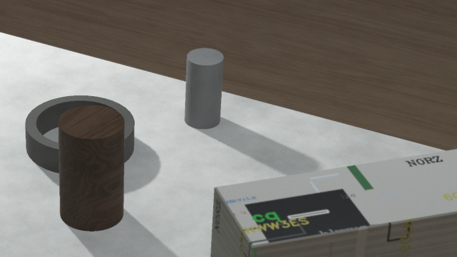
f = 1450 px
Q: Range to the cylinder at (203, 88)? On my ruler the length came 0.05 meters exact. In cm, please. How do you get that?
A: Actual size ≈ 5.0 cm, as given
Opposite edges: (202, 129), (205, 48)
Size in pixels = √((205 − 202)² + (129 − 48)²) = 81 px
Depth = focal length × actual size ÷ size in pixels = 1450 × 5.0 ÷ 81 = 89.5 cm
